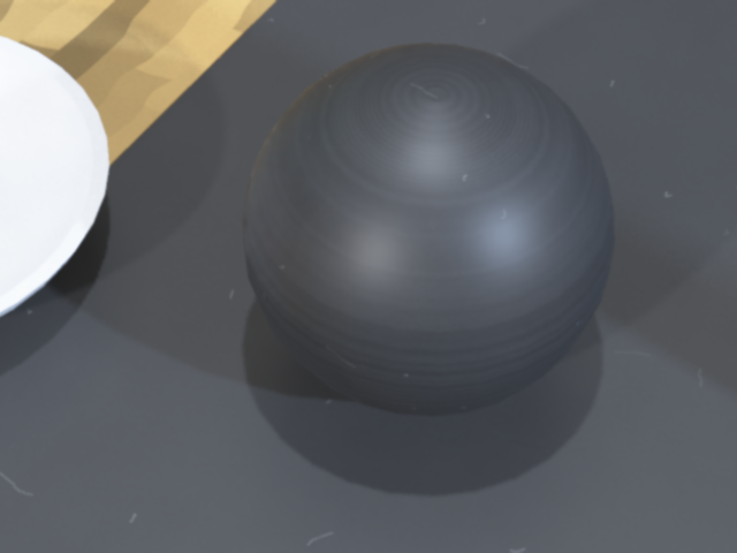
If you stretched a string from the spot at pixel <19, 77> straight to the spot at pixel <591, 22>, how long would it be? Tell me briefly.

About 132 mm.

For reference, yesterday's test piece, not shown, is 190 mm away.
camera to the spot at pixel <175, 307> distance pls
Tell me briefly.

336 mm, roughly.

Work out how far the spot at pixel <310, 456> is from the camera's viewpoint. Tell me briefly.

313 mm or so.

